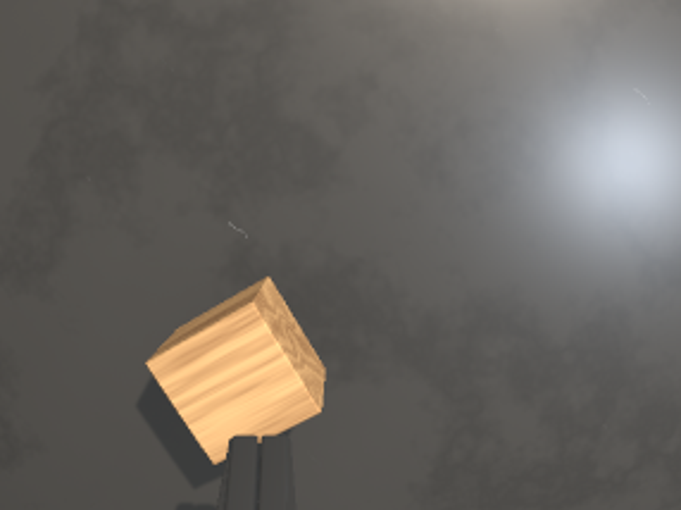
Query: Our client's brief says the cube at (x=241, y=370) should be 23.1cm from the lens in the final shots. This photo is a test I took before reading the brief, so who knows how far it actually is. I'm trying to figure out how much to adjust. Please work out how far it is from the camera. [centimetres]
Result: About 18.5cm from the camera.
